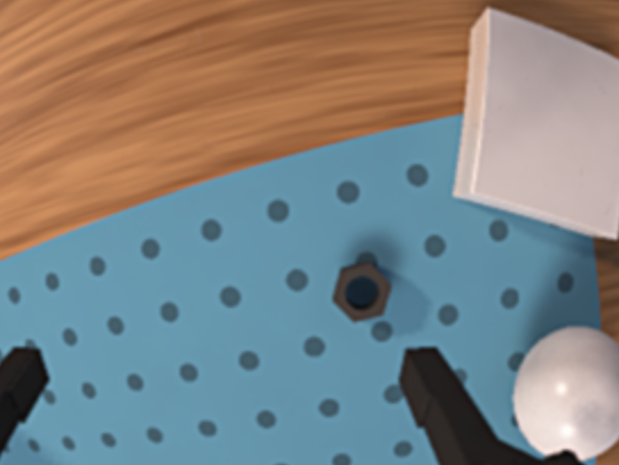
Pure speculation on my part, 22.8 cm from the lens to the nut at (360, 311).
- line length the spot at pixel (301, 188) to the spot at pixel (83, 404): 19 cm
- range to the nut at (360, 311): 19.7 cm
